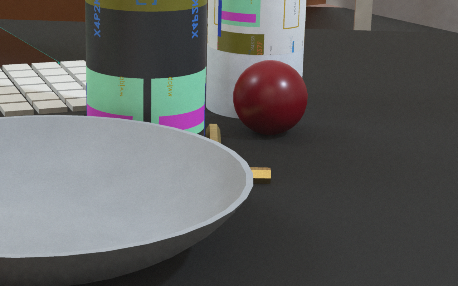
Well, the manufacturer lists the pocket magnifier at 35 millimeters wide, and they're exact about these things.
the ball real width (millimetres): 42
